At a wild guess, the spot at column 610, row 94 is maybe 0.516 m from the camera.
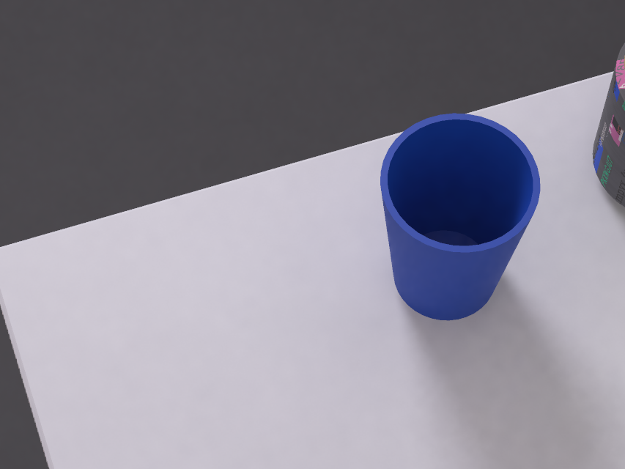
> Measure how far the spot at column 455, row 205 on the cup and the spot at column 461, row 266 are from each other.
0.069 m
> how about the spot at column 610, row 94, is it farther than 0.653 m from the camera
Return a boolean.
True
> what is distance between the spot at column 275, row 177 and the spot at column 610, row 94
0.158 m
